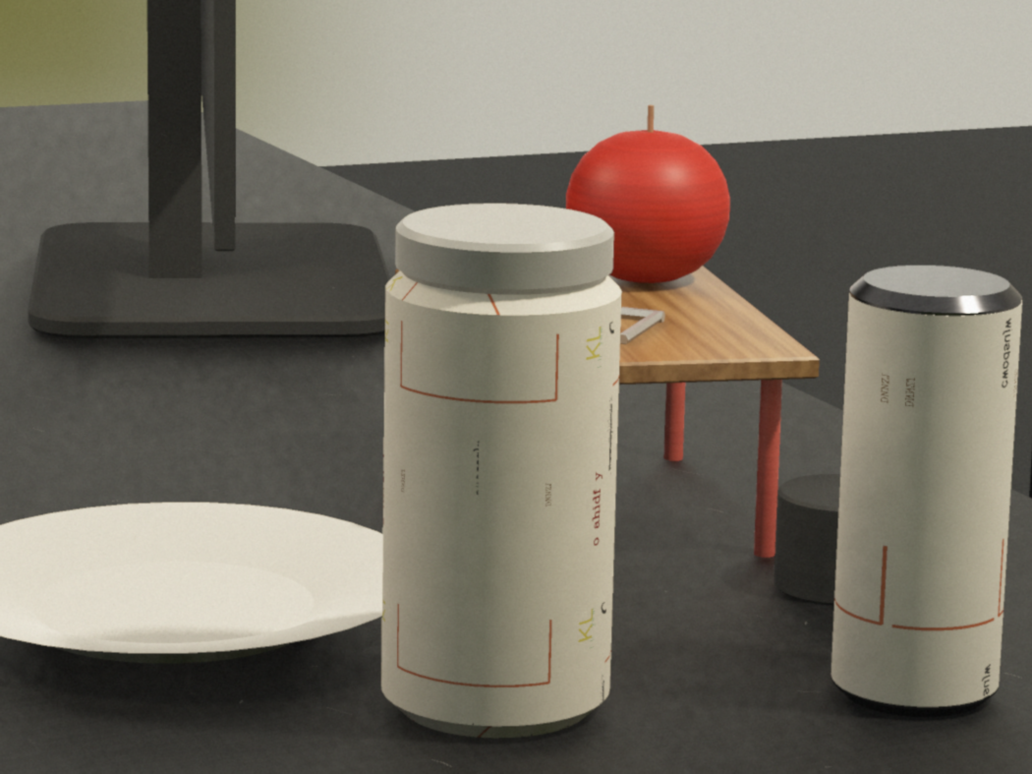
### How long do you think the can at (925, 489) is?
14 centimetres, roughly.

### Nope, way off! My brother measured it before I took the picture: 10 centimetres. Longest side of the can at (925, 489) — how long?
I'll go with the given 10 centimetres.

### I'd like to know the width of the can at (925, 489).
3.7 centimetres wide.

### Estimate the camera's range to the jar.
The depth is 66.4 centimetres.

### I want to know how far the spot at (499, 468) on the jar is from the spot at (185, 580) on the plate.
Straight line: 14 centimetres.

